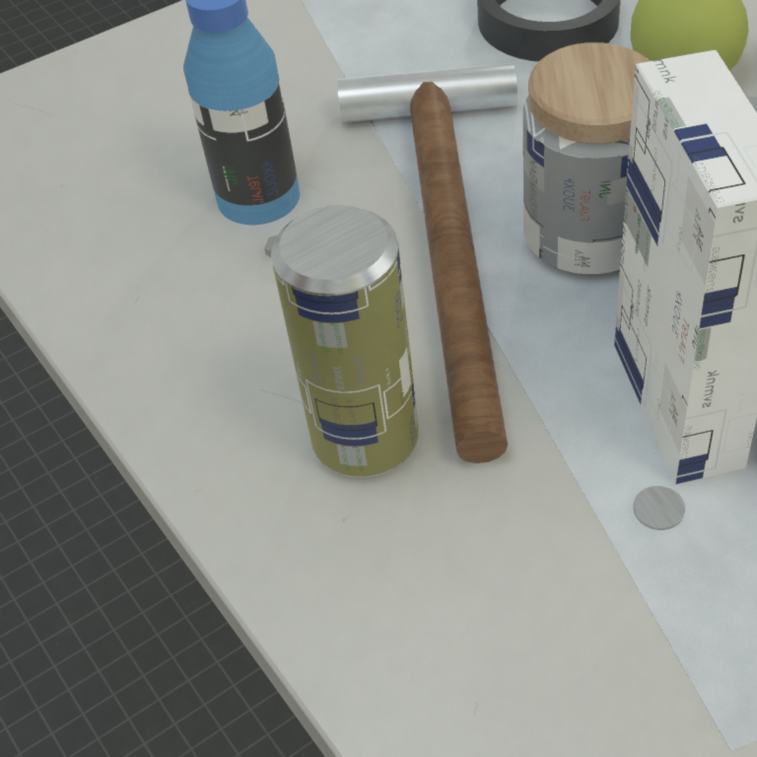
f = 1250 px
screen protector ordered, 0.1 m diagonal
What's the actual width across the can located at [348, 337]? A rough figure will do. 0.05 m
